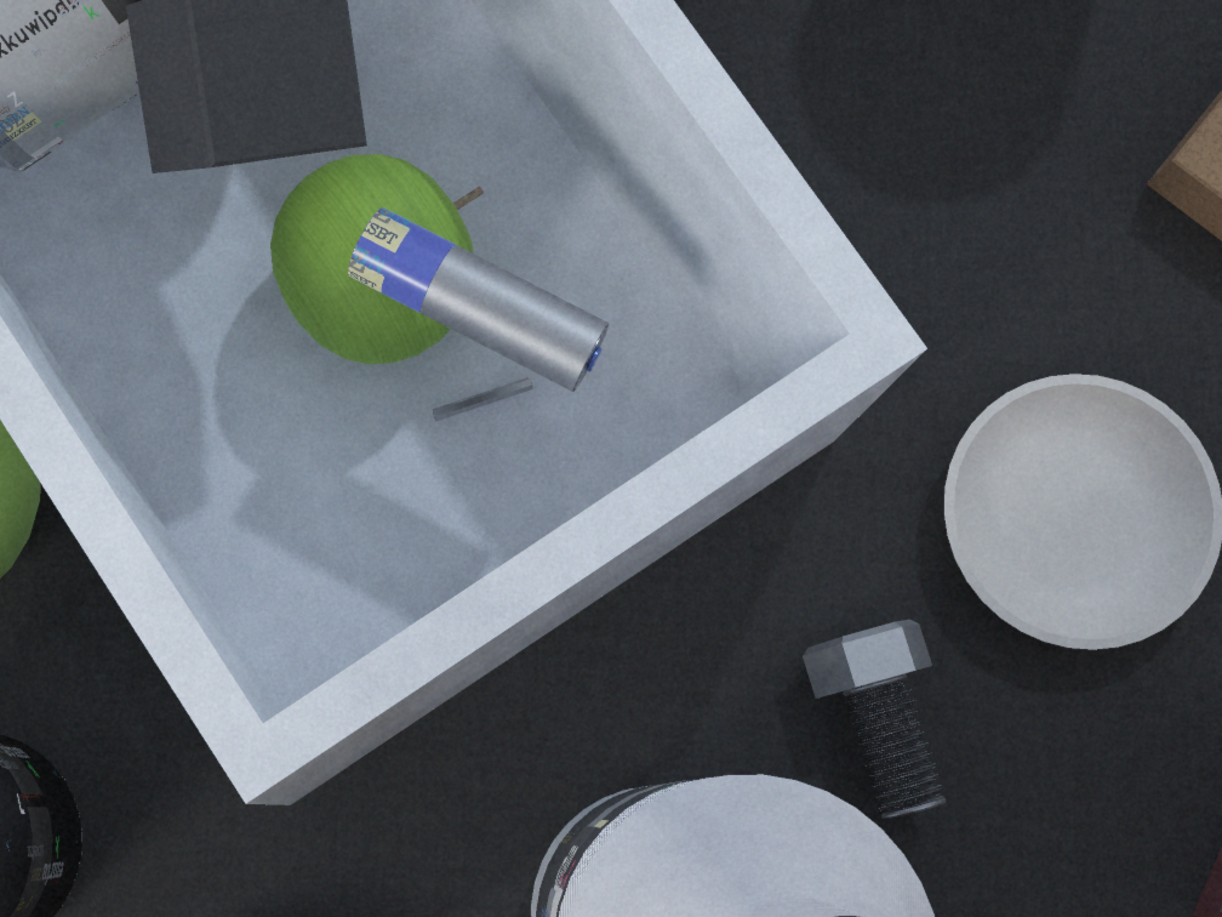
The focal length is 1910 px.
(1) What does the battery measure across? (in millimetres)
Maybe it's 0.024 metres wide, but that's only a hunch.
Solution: 20 millimeters
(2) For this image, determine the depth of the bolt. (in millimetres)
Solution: 555 millimeters
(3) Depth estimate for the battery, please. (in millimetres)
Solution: 511 millimeters
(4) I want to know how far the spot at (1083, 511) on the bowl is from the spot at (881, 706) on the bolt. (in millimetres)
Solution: 92 millimeters
